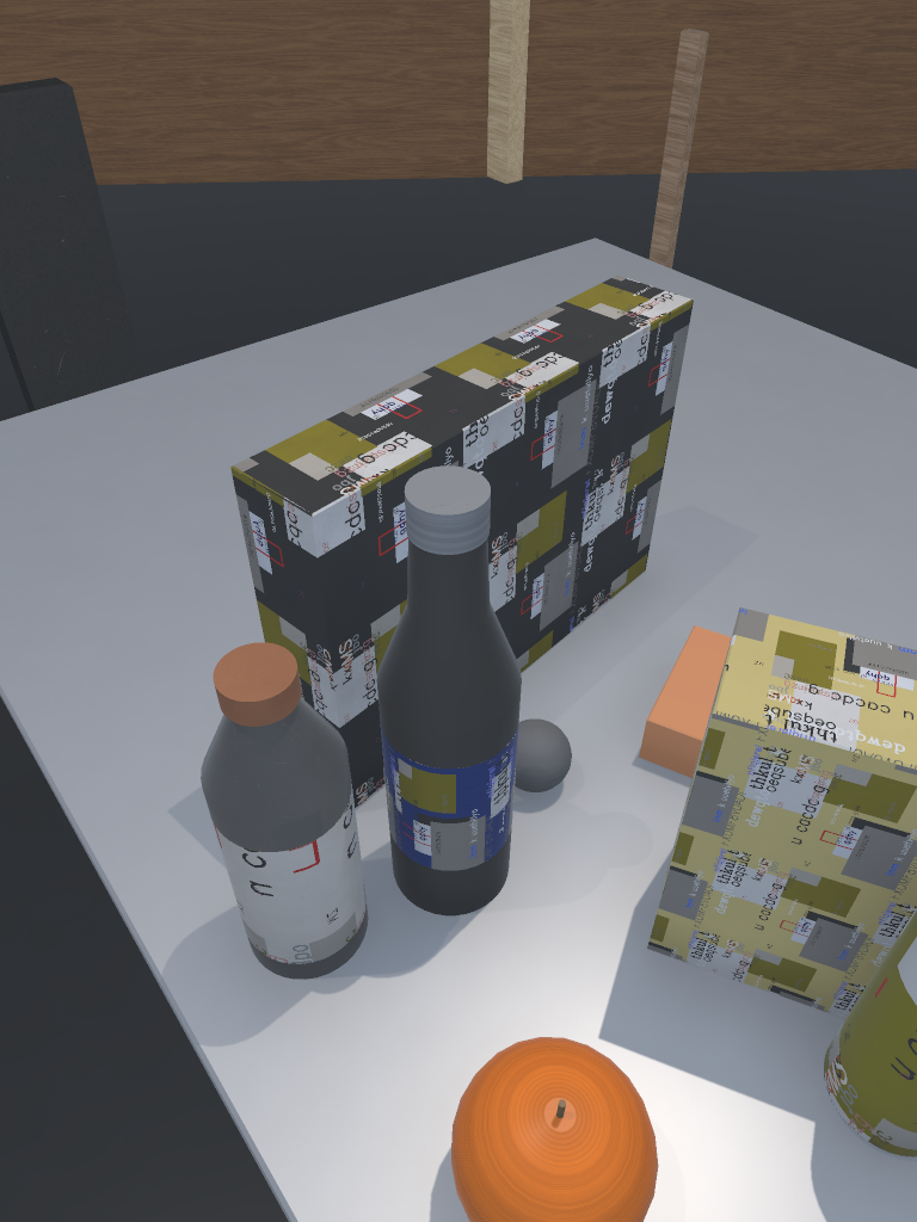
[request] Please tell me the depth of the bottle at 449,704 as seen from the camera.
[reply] 351 millimetres
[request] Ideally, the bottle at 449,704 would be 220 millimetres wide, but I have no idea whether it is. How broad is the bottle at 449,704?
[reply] 57 millimetres
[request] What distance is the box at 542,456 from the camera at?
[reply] 469 millimetres
